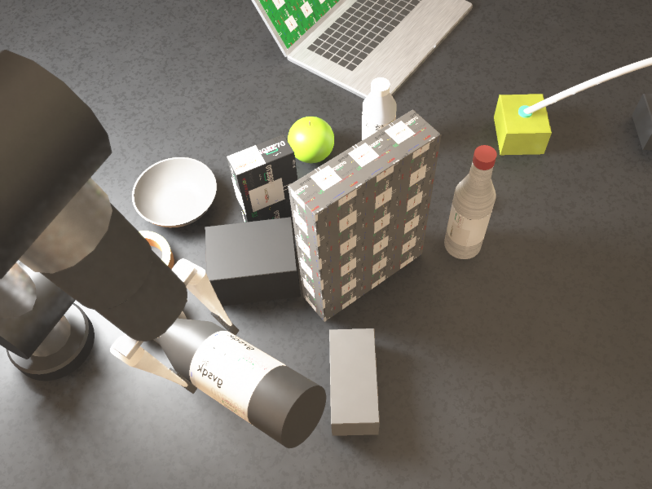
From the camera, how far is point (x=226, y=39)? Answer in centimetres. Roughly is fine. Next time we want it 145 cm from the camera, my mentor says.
140

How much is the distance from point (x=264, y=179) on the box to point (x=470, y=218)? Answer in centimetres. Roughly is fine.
31

